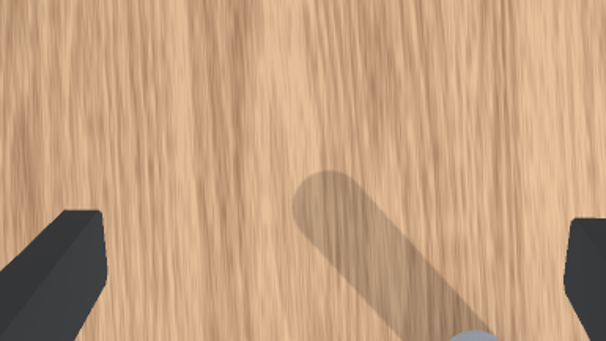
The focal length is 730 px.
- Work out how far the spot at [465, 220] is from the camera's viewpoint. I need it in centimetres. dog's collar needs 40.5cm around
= 27.5
